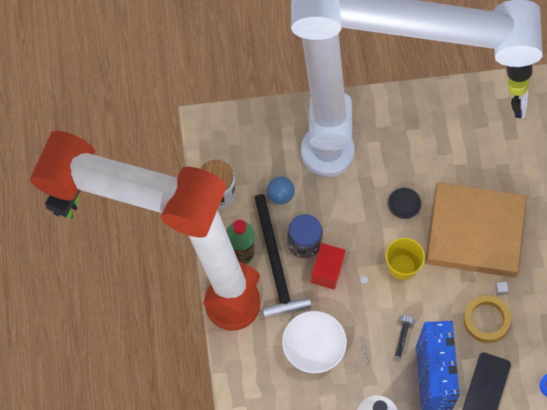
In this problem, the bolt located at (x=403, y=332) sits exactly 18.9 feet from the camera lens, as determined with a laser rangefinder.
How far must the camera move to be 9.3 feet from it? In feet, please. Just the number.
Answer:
9.6
